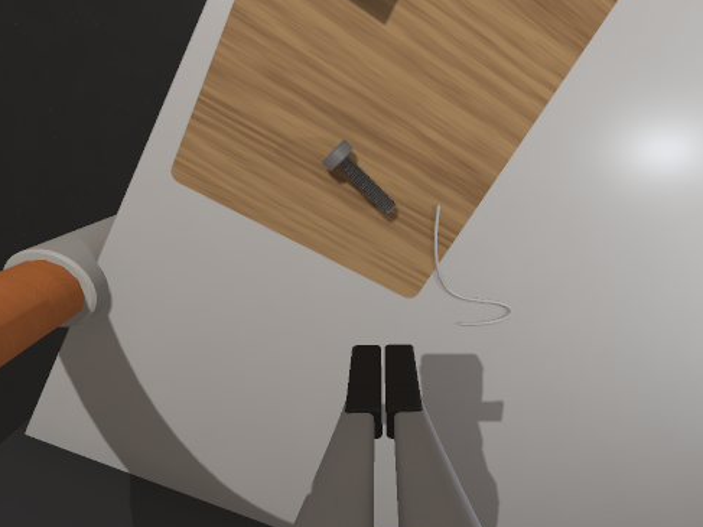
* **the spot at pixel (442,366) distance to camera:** 42.7 centimeters.
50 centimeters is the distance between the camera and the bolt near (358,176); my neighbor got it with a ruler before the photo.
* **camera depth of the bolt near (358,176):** 50 centimeters.
